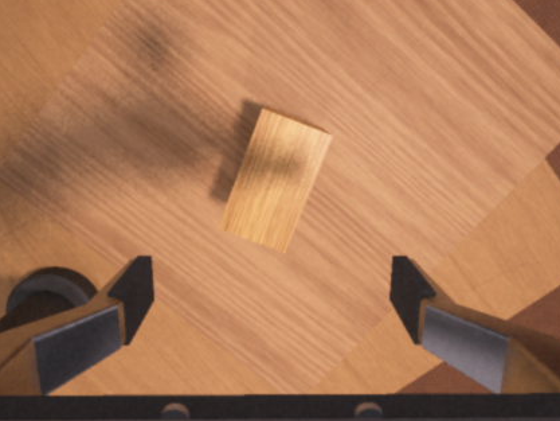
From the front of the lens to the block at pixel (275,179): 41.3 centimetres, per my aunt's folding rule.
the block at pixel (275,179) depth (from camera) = 41.3 centimetres
